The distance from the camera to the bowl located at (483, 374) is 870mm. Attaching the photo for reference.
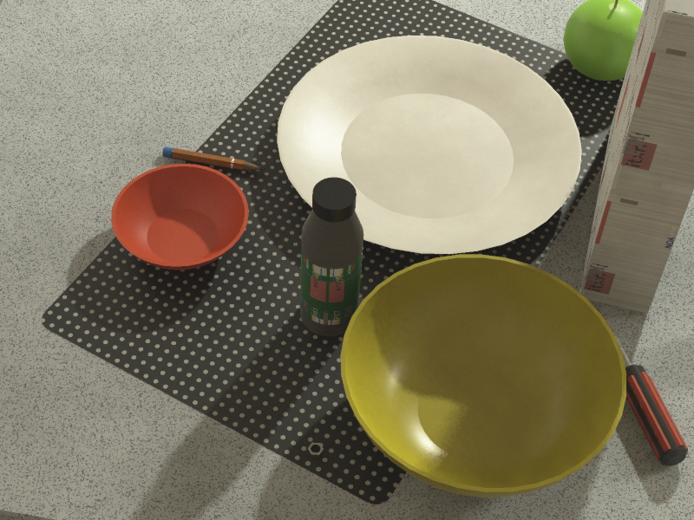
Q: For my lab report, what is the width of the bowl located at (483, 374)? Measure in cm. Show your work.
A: Depth = 87.0 cm (as stated)
Edge pixels: (342, 376), (625, 376)
Size in the image = 625 - 342 = 283 px
Focal length ~ 1270 px
Actual size = depth * size in the image / focal length = 87.0 * 283 / 1270 = 19.4 cm
